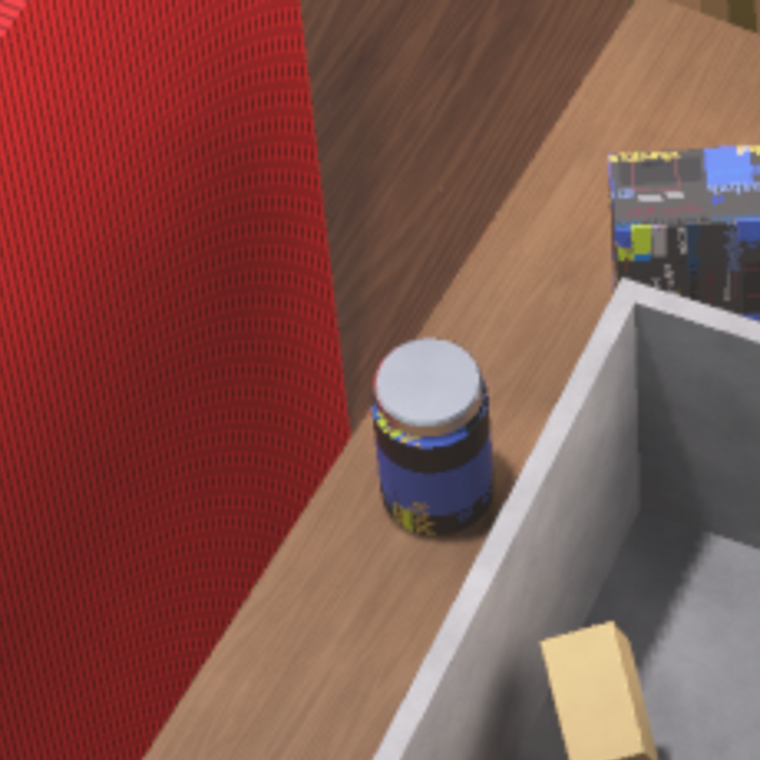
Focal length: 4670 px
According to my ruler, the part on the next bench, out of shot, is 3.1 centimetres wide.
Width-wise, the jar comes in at 7 centimetres.
